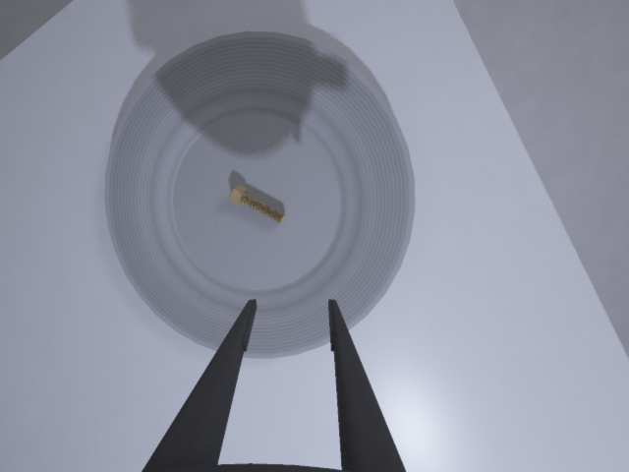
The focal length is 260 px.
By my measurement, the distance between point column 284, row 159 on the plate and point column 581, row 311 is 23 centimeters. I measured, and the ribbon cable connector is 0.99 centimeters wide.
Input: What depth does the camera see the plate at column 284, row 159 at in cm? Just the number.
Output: 19.2
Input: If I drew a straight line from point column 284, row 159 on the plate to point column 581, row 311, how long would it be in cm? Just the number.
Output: 23
